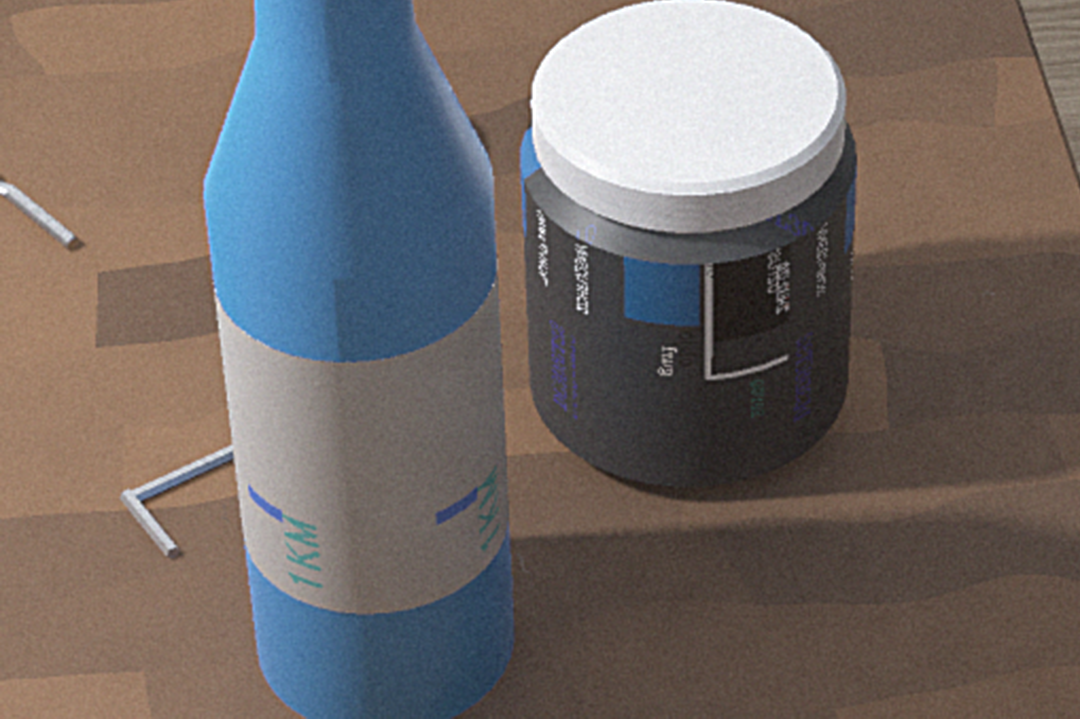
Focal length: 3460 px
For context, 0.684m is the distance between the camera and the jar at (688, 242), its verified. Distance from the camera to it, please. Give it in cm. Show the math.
Distance from the camera = 68.4 cm (as stated)
Answer: 68.4 cm
